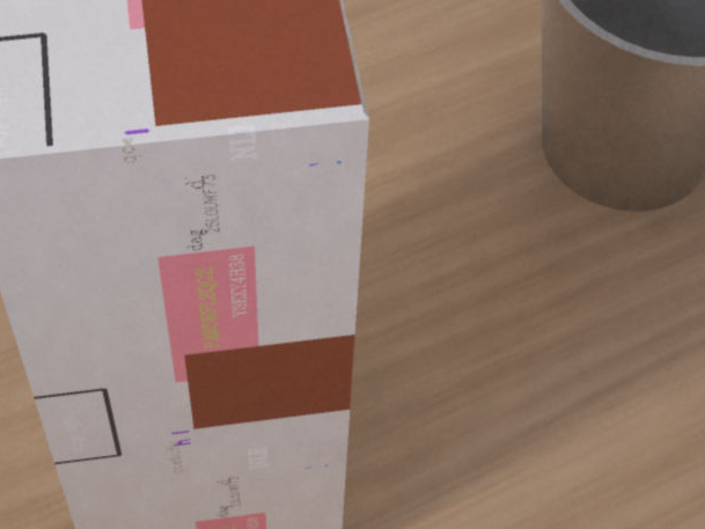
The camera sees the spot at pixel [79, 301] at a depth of 26.7 cm.
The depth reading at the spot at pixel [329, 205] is 25.4 cm.
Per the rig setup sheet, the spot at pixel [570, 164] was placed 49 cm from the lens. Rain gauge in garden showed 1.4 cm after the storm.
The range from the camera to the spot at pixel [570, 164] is 49 cm.
